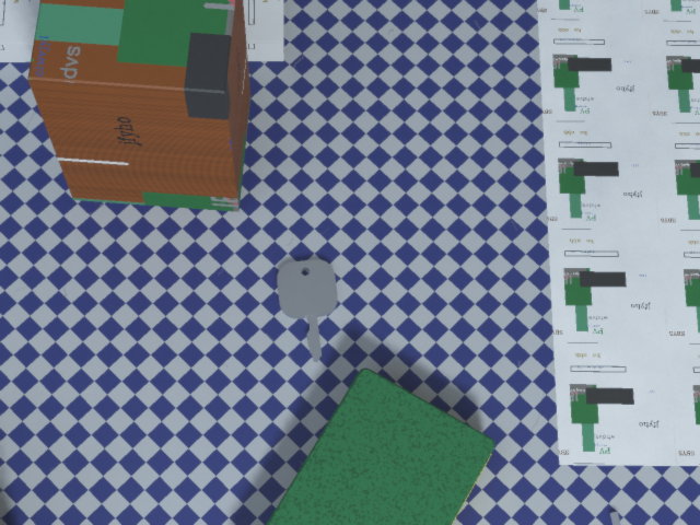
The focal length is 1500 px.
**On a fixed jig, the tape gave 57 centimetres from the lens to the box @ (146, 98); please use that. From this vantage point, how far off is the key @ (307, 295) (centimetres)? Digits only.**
65.4

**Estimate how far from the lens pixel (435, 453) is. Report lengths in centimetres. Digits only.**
60.8

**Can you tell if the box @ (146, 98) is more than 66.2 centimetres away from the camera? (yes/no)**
no

